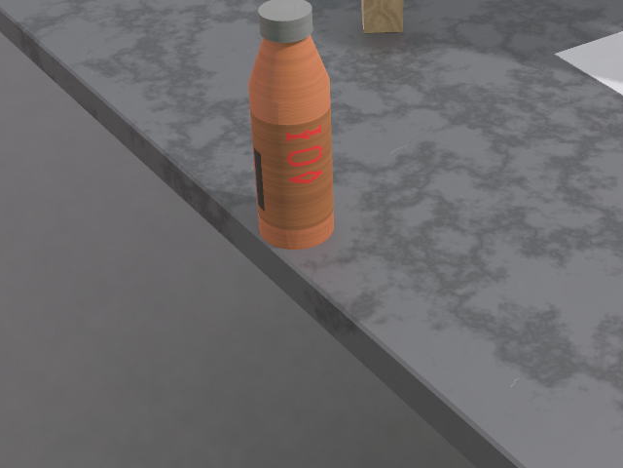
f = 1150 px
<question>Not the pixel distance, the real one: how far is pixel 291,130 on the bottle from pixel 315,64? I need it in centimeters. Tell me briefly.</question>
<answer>~3.9 centimeters</answer>
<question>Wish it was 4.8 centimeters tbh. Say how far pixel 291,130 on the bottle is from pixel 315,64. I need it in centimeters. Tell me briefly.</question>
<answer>approx 3.9 centimeters</answer>
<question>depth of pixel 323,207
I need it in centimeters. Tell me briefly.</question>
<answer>Maybe 69.9 centimeters.</answer>
